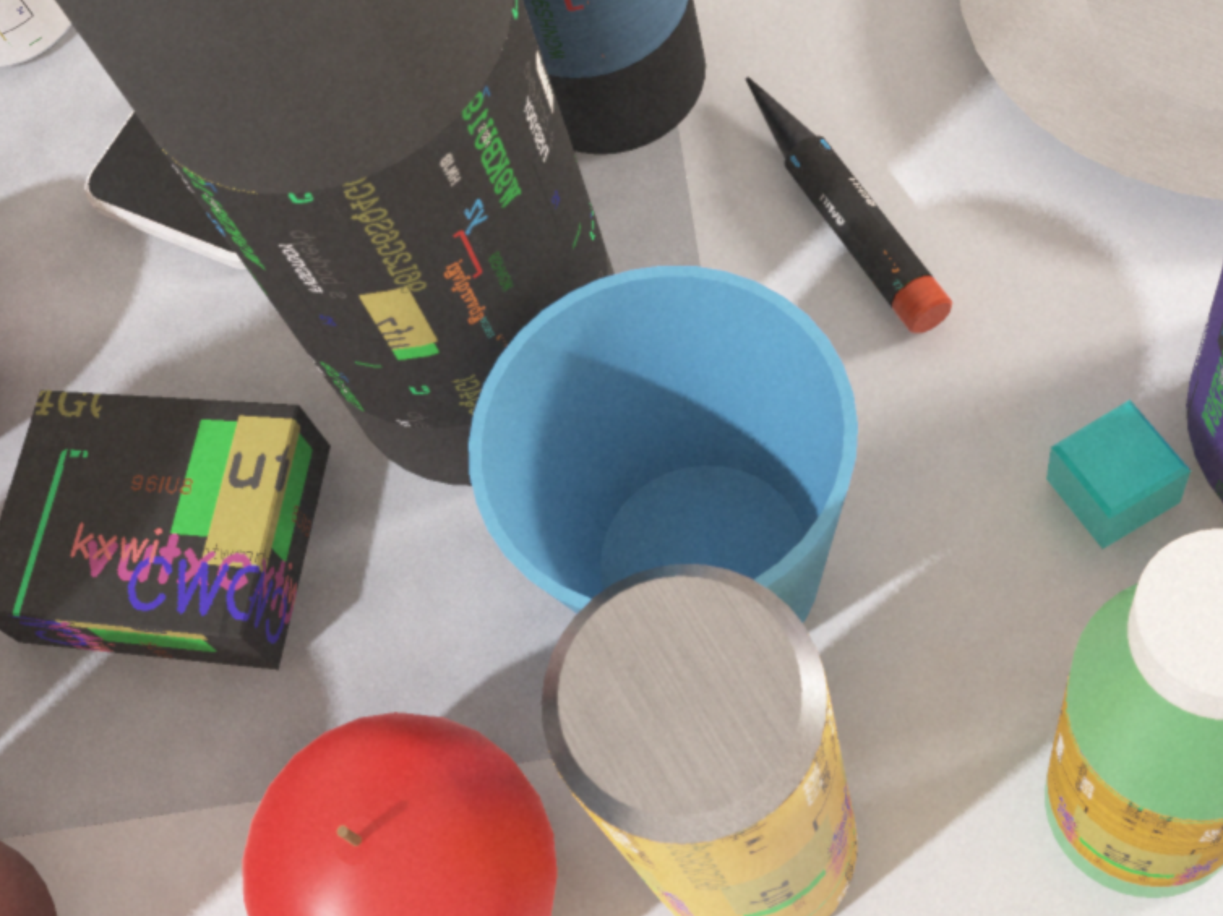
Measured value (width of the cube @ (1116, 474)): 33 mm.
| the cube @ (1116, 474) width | 33 mm |
